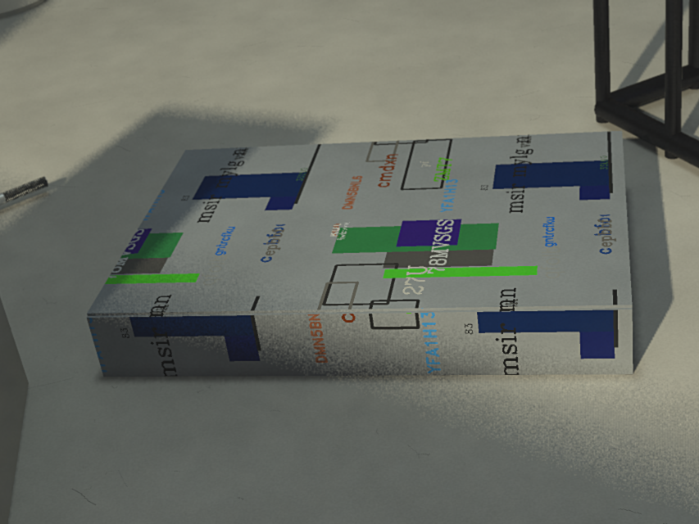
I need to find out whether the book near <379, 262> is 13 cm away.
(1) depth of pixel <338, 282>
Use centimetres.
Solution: around 39.7 cm
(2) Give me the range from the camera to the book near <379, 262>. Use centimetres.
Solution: around 40.5 cm
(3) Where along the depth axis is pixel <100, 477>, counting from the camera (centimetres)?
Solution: around 36.8 cm
